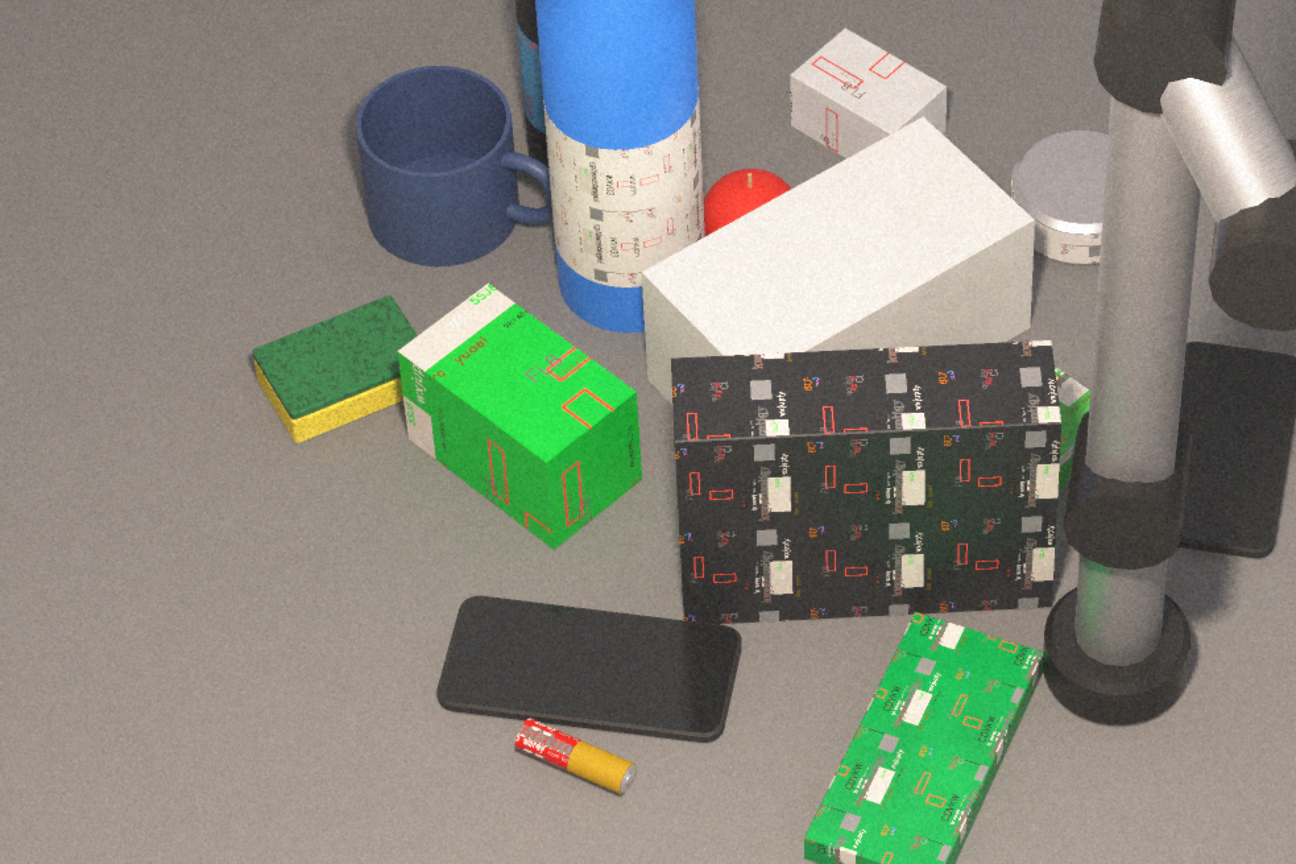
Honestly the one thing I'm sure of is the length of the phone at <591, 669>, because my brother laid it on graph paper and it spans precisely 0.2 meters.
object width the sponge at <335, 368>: 0.11 meters.
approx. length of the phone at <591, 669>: 0.2 meters.
